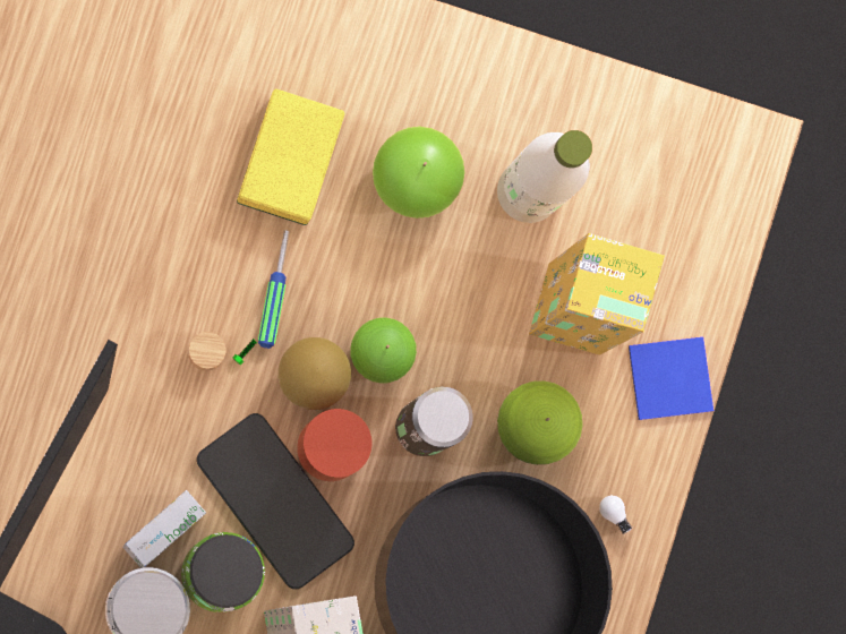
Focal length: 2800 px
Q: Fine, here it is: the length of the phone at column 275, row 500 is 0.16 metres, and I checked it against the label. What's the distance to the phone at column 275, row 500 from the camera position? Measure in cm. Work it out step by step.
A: Real size = 16.0 cm, as given
Edge pixels: (224, 432), (325, 569)
Size in pixels = sqrt((325 - 224)^2 + (569 - 432)^2) = 170 px
Distance = focal length * real size / size in pixels = 2800 * 16.0 / 170 = 263.5 cm
